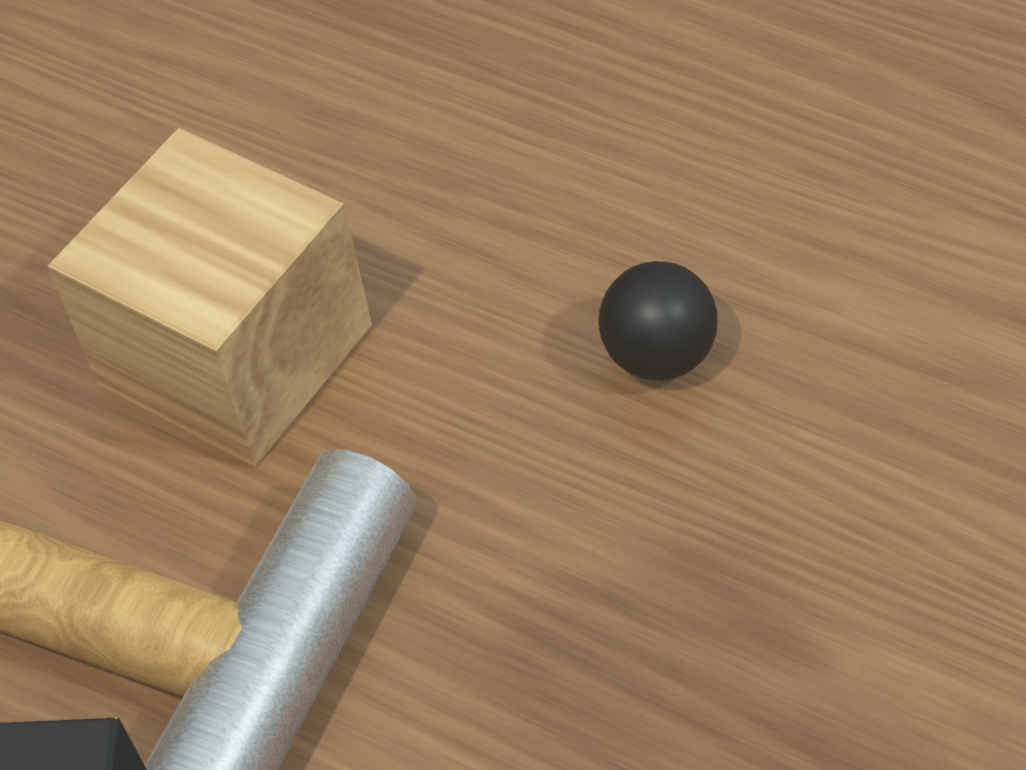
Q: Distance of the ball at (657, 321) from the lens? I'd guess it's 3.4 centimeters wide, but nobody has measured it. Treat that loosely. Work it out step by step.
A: Real span: about 3.0 cm
Opposite edges: (599, 320), (716, 320)
Apparent span = 716 - 599 = 117 px
Focal length: about 2060 px
Distance = focal length * real span / apparent span = 2060 * 3.0 / 117 = 52.8 cm
